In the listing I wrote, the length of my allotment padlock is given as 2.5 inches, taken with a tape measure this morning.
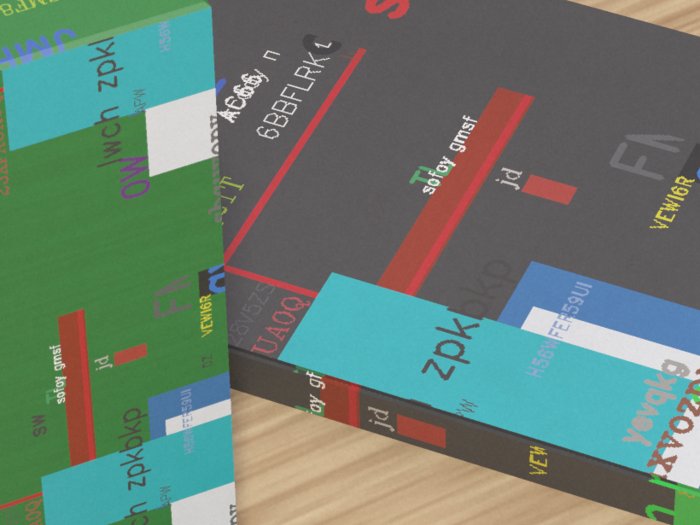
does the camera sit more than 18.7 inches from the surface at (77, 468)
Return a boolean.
True
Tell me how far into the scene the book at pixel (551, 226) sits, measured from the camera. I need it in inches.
33.1 inches
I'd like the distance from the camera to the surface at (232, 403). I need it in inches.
32.3 inches
